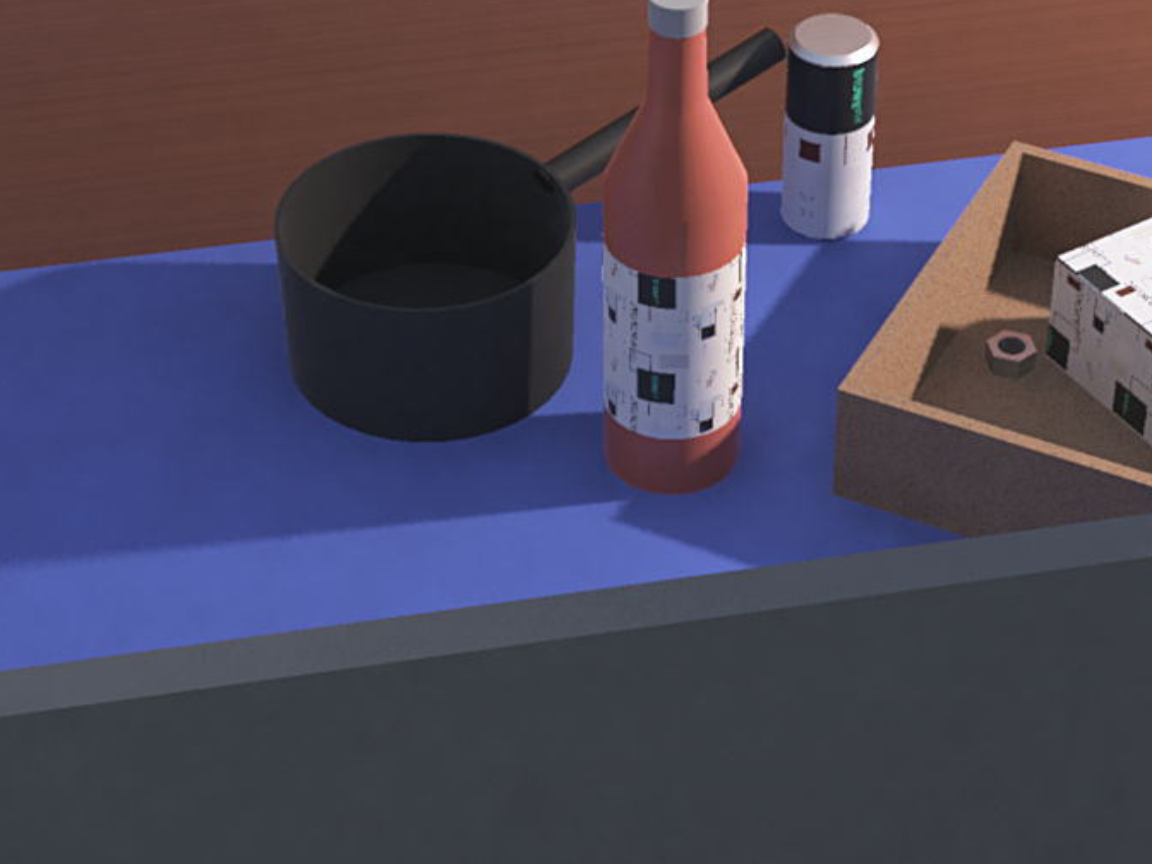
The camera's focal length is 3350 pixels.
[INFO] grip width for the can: 0.05 m
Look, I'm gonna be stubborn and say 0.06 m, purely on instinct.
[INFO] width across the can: 0.05 m
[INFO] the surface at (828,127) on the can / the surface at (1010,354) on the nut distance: 0.17 m
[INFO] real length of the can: 0.14 m
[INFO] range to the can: 1.97 m
